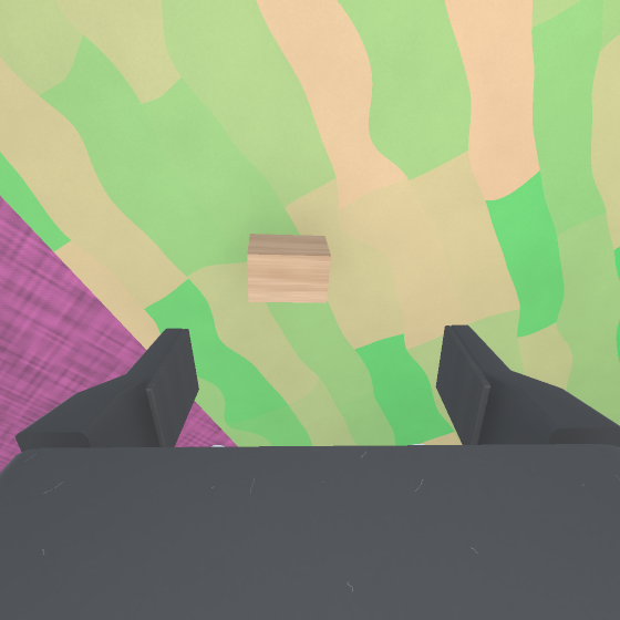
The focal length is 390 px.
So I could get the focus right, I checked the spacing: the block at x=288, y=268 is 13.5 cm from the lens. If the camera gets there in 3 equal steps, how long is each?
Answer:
4.5 cm
